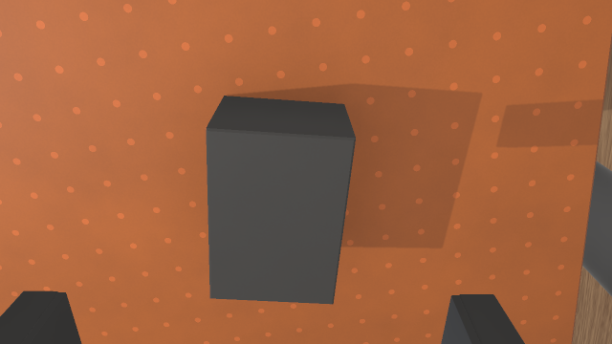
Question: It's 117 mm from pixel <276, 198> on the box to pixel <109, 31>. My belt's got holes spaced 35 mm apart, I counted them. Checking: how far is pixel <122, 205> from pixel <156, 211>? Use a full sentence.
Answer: From pixel <122, 205> to pixel <156, 211> it is 19 mm.

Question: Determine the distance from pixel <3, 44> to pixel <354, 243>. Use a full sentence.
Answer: The segment joining pixel <3, 44> and pixel <354, 243> has a length of 216 mm.

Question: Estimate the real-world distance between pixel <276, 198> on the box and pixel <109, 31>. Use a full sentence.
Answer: In the real scene, pixel <276, 198> on the box and pixel <109, 31> are separated by 117 mm, point to point.

